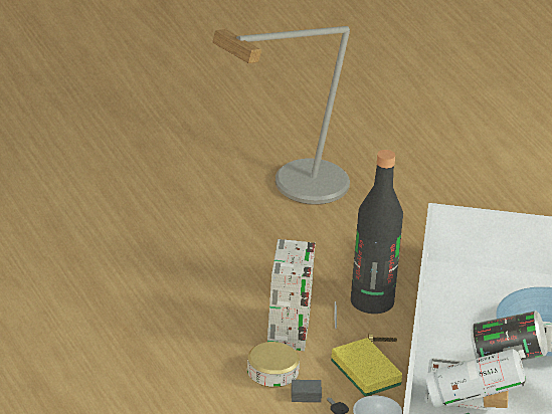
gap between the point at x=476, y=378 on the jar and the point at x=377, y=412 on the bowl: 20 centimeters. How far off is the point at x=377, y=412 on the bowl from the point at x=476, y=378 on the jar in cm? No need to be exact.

20

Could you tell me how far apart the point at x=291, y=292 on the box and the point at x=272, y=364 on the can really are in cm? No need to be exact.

13

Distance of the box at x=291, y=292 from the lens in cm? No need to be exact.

403

